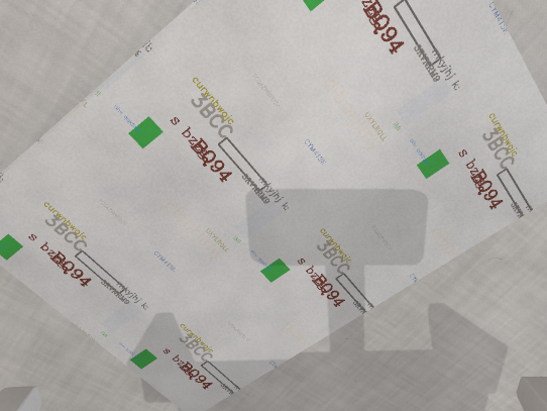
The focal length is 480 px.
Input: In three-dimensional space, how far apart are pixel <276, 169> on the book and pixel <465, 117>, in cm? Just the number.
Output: 7
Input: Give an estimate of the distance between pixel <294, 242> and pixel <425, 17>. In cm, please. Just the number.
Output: 9.3
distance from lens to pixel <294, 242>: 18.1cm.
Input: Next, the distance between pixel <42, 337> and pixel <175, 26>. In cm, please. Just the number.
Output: 14.6
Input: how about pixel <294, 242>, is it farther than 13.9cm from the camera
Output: yes
